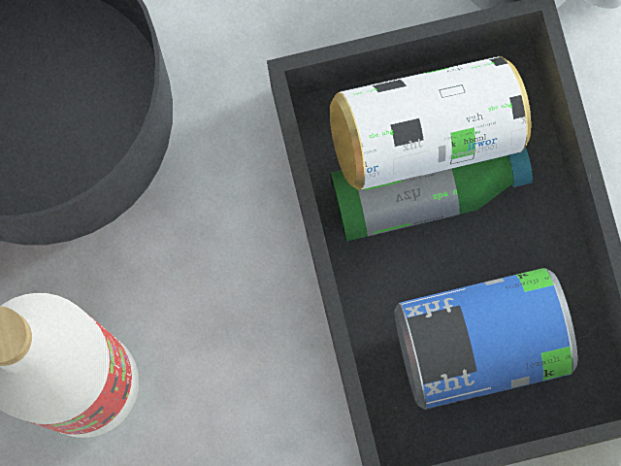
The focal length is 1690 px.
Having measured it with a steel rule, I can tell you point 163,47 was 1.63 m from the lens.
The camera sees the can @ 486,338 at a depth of 1.47 m.
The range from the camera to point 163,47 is 1.63 m.
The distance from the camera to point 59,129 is 1.61 m.
